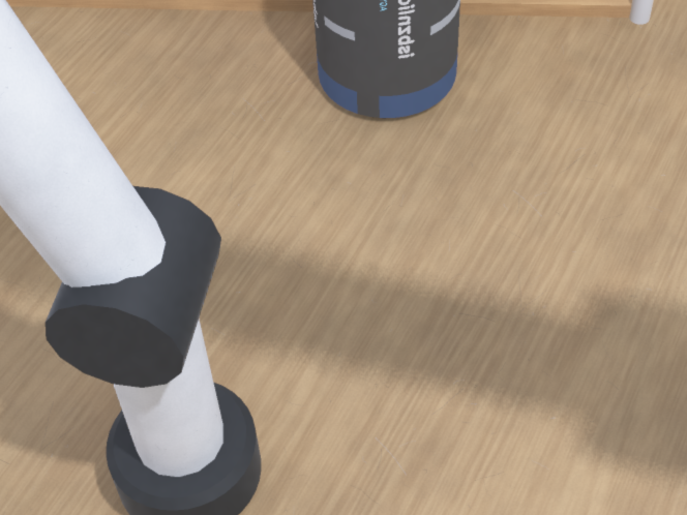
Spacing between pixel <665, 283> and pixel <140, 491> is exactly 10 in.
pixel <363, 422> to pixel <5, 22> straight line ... 9.9 in.
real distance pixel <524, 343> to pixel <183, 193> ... 7.3 in.
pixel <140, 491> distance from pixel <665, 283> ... 10 in.
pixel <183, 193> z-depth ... 22.7 in.
